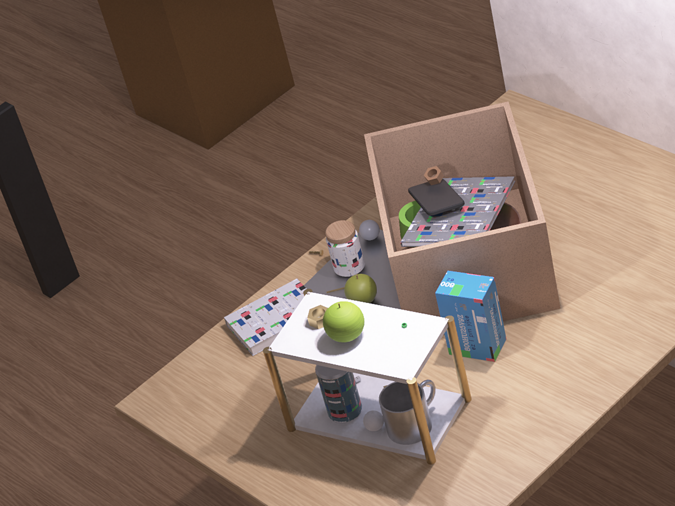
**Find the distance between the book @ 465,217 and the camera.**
I'd estimate 11.8 ft.

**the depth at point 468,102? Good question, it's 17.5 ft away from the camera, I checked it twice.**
The stated value is 17.5 ft.

